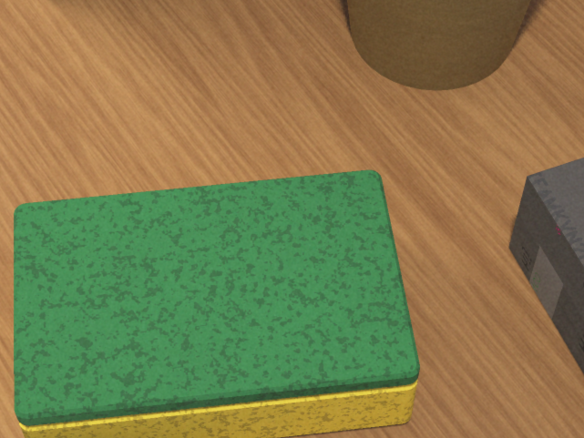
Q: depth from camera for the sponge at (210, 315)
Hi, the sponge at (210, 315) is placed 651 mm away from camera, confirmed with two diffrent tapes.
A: 651 mm
